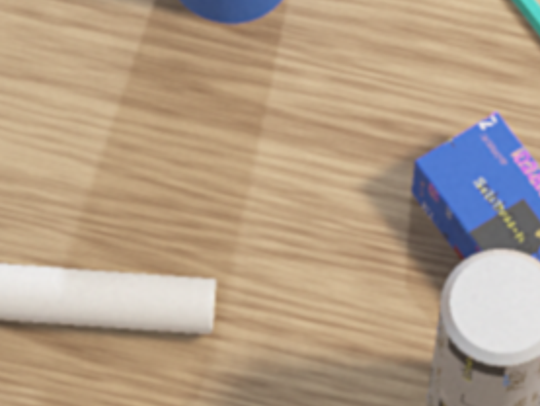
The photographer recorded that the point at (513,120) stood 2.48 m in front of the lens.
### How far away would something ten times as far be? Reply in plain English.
That would be 24.8 m.

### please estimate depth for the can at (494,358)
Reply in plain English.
It's 2.23 m away.

